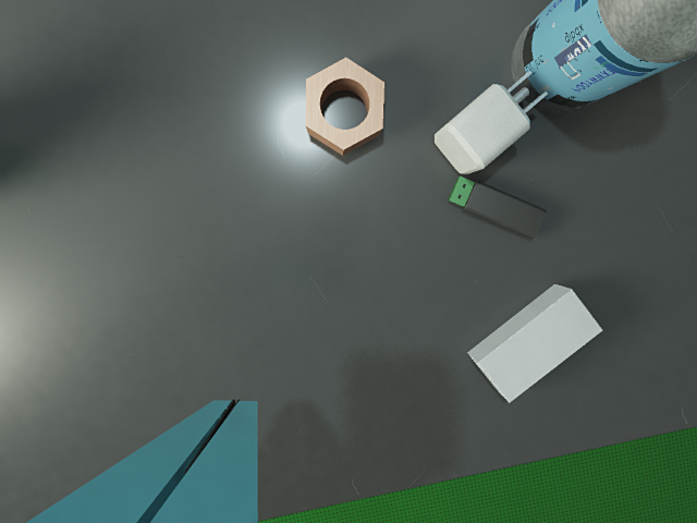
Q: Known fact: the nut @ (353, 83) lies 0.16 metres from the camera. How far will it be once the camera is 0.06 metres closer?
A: 0.1 metres.
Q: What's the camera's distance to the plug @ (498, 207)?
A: Approximately 0.17 metres.
